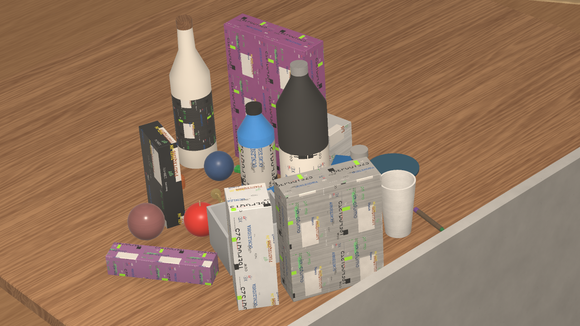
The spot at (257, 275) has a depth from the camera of 2.47 m.
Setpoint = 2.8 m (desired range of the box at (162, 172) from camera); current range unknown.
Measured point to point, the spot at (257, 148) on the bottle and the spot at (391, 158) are 0.29 m apart.
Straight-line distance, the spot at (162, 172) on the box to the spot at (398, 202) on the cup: 0.42 m.
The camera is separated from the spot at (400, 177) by 2.64 m.
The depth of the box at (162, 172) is 2.65 m.
